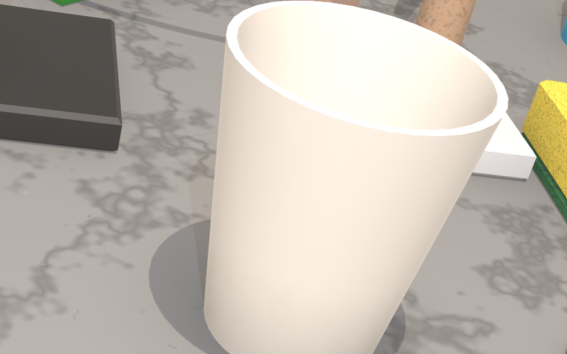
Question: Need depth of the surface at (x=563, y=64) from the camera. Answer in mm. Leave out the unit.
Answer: 600

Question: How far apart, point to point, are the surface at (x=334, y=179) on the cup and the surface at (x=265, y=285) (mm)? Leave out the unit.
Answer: 45

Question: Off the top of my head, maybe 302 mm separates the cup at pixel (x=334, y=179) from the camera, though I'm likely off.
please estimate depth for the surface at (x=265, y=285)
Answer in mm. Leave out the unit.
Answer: 305

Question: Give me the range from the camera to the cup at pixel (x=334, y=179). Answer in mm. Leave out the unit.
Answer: 277

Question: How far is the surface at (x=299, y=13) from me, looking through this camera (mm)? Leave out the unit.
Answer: 327

